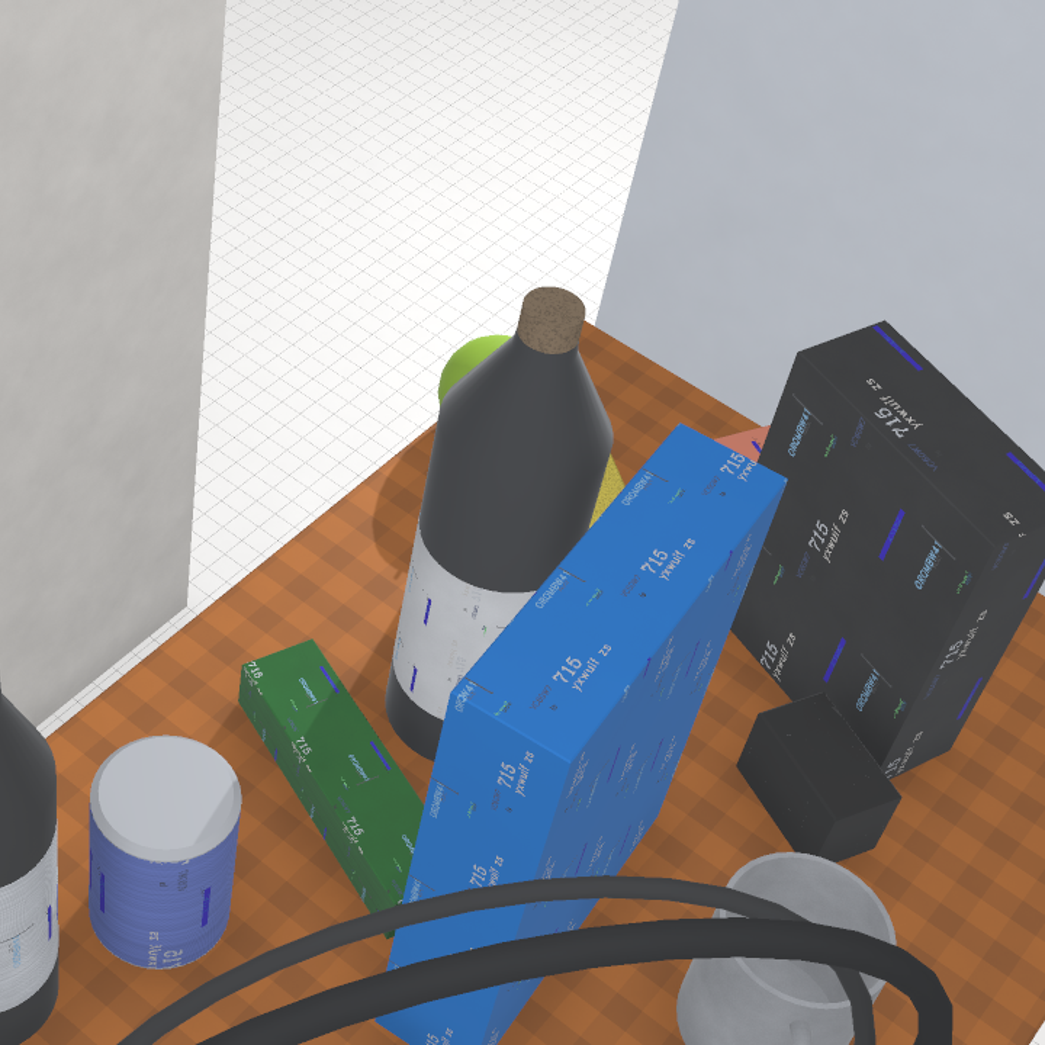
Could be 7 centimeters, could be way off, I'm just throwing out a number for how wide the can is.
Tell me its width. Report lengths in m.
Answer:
about 0.072 meters
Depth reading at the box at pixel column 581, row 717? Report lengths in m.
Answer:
about 0.801 meters
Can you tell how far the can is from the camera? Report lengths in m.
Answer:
about 0.937 meters
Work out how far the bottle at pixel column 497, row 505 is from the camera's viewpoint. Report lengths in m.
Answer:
about 0.964 meters
